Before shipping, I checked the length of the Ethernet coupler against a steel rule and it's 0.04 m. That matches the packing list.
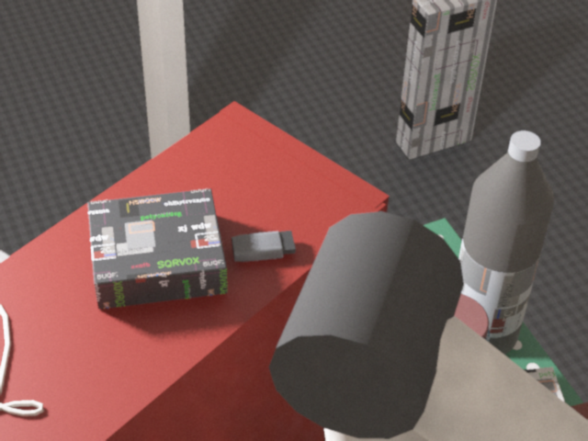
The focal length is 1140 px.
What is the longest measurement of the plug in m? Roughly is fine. 0.04 m
